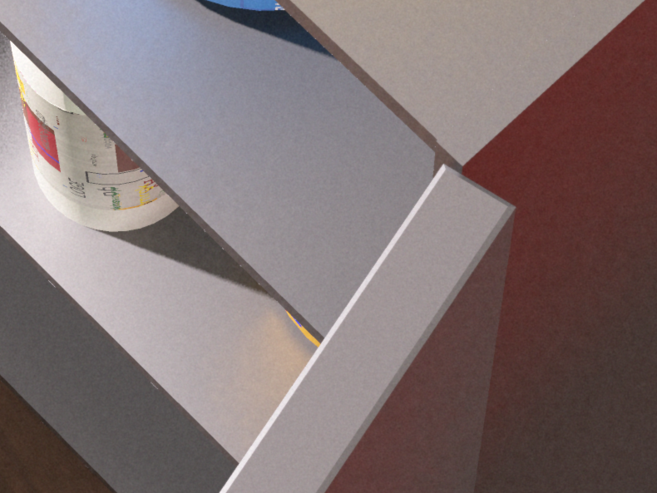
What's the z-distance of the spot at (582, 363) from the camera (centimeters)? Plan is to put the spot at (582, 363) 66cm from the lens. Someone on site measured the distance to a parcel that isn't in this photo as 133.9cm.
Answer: 82.3
